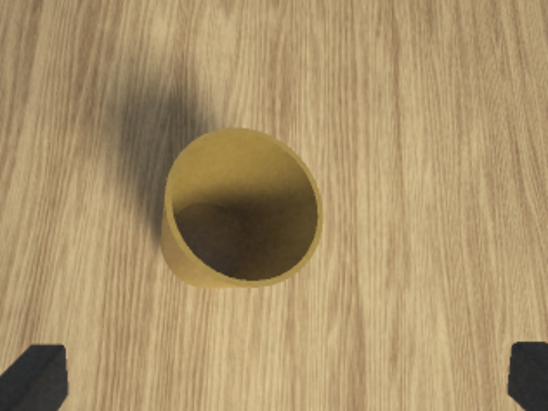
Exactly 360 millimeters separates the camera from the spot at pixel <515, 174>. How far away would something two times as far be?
720 millimeters
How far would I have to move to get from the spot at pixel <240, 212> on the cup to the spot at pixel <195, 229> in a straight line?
25 millimeters
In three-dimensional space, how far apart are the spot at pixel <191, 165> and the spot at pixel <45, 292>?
88 millimeters
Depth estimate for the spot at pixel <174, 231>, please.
188 millimeters
